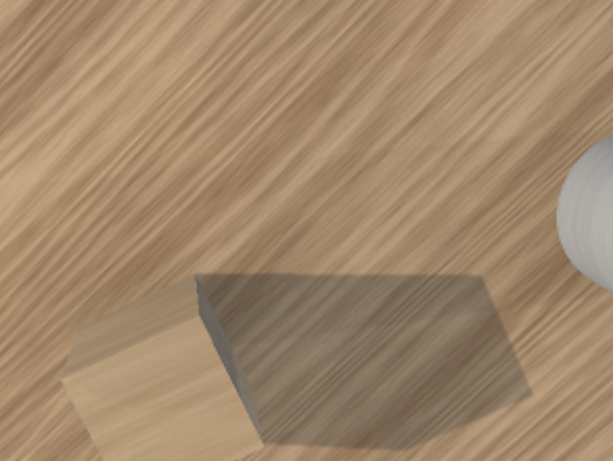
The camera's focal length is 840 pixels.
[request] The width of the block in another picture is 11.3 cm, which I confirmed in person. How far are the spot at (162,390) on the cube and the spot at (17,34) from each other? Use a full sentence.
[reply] As the crow flies, the spot at (162,390) on the cube to the spot at (17,34) is 9.3 cm.
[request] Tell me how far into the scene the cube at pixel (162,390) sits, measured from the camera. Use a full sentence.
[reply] The camera sees the cube at pixel (162,390) at a depth of 18.6 cm.
